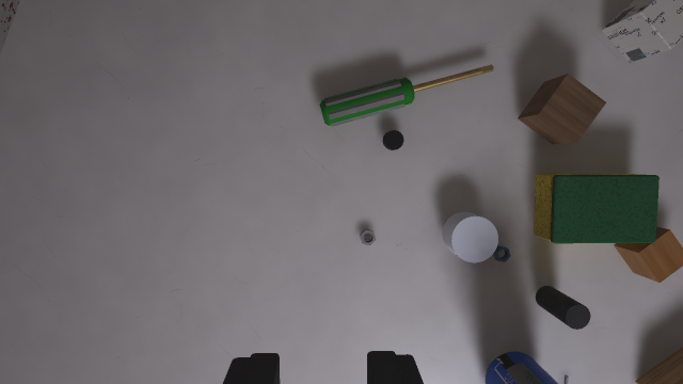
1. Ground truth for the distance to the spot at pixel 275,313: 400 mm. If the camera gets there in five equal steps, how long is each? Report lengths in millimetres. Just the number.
80
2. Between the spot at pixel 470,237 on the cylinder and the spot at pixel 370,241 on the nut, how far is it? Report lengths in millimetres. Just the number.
86
